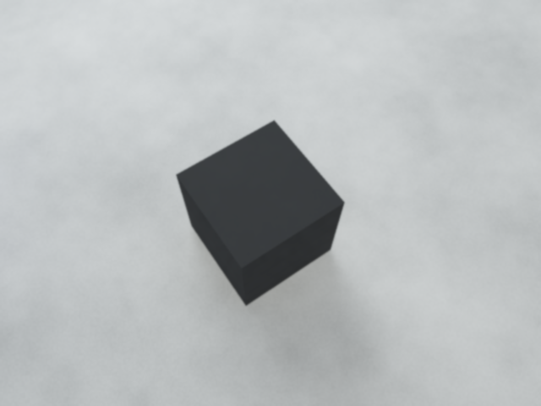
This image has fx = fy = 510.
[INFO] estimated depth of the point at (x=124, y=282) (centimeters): 22.8
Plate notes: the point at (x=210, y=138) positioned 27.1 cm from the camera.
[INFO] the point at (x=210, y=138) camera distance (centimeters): 27.1
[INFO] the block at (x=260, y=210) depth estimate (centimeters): 19.7
